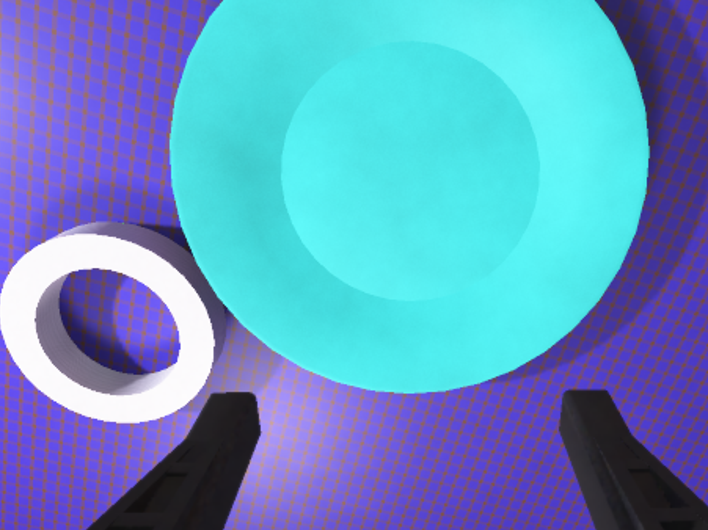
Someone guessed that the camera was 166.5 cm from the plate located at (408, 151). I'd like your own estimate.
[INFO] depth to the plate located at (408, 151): 31.4 cm.
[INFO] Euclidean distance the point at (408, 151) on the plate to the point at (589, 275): 11.6 cm.
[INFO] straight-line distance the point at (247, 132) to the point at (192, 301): 9.3 cm.
